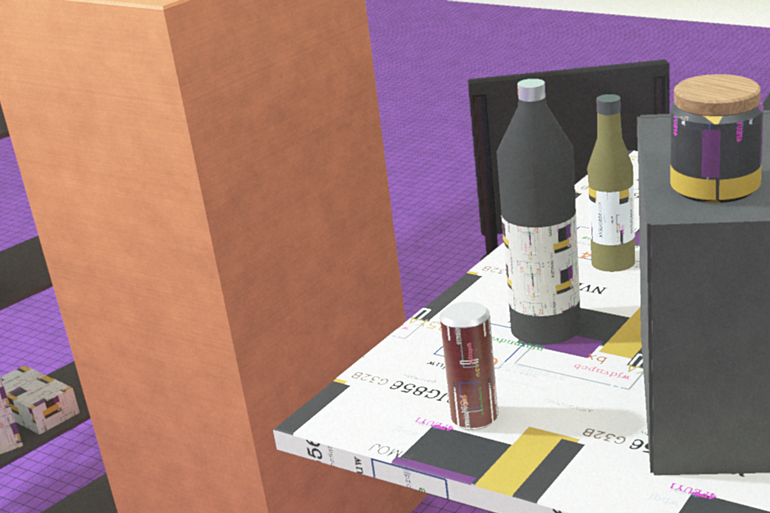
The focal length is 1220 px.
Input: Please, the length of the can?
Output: I'd put the can at 0.14 metres.
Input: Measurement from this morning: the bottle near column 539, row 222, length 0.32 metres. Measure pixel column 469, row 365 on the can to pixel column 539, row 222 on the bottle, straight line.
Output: 0.21 metres
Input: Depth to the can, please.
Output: 1.28 metres from the camera.
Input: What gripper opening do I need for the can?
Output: 0.05 metres wide.
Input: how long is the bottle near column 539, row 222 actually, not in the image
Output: It's 0.32 metres long.
